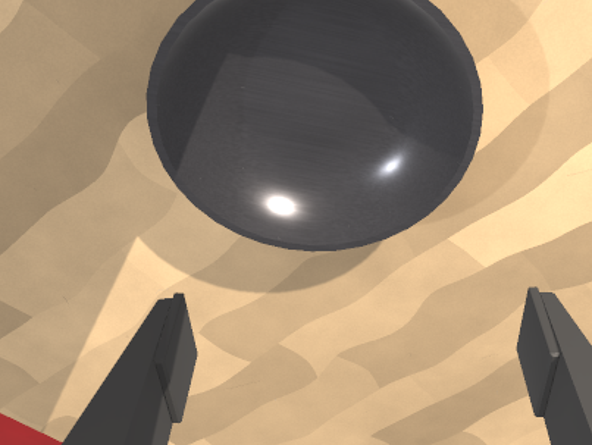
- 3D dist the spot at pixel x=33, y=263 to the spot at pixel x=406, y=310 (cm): 16
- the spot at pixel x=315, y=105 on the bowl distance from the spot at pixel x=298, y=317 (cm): 11
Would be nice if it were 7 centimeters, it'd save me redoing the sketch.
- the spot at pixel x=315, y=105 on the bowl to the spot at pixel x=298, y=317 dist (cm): 11
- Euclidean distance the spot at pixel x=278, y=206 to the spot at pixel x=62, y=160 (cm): 8
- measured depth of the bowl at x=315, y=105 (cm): 22
